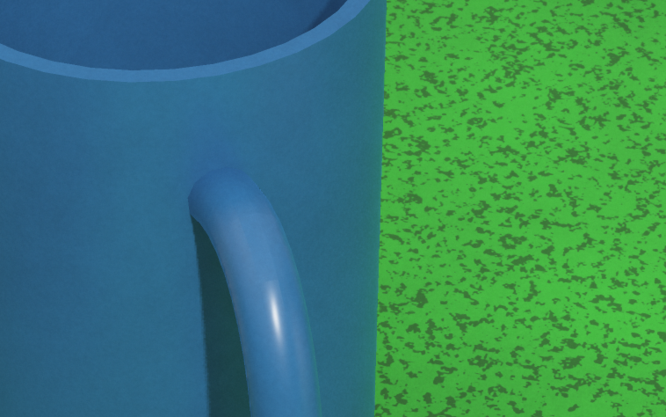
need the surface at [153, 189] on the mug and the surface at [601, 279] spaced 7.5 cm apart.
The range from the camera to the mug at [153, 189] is 37.5 cm.
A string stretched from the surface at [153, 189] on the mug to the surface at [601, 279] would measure 15.6 cm.
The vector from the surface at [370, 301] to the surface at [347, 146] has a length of 3.9 cm.
